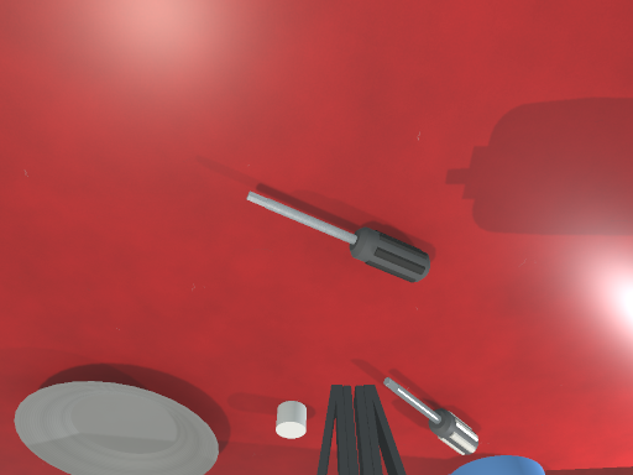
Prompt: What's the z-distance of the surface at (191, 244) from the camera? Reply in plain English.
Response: About 9.2 inches.

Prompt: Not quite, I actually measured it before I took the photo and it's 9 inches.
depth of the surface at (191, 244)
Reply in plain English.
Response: No need to estimate: it's 9 inches.

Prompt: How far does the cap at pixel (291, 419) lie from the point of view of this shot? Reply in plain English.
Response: 11.8 inches from the camera.

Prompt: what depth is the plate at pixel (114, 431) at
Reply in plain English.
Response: 13 inches.

